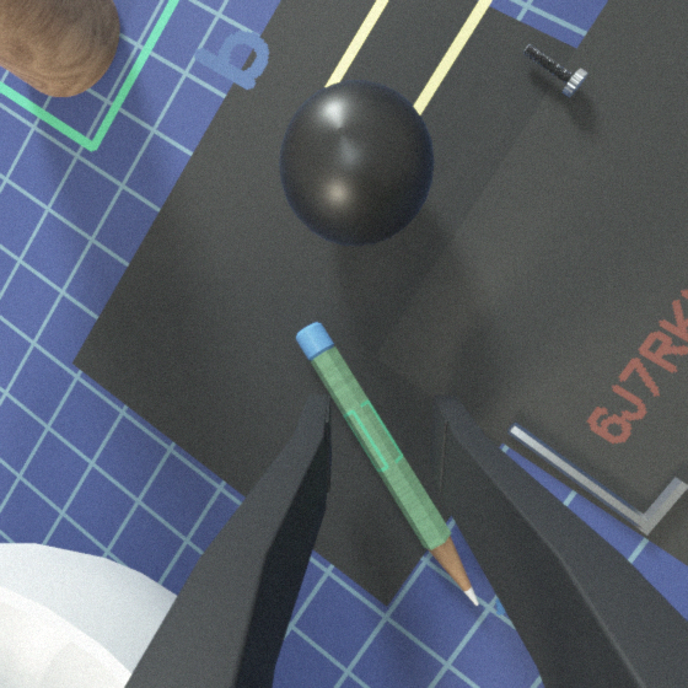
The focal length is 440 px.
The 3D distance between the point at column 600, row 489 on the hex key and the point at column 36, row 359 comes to 7.8 in.
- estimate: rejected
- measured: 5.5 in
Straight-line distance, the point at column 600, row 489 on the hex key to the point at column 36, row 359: 5.5 in.
